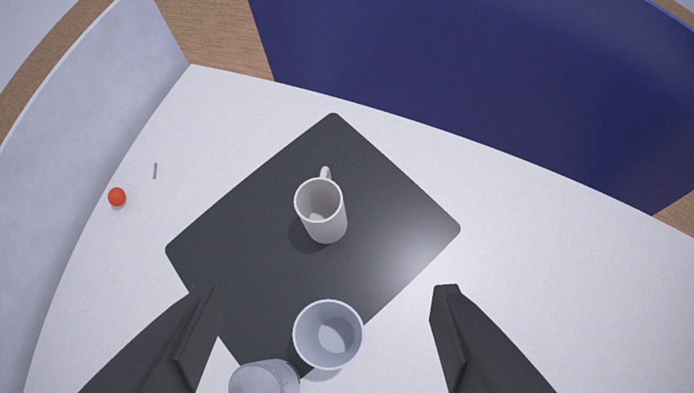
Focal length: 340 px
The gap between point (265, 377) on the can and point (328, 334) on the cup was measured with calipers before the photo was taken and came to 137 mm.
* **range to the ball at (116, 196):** 567 mm
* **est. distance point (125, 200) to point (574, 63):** 1016 mm
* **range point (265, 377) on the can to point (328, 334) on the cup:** 137 mm
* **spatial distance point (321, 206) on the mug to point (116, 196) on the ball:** 411 mm
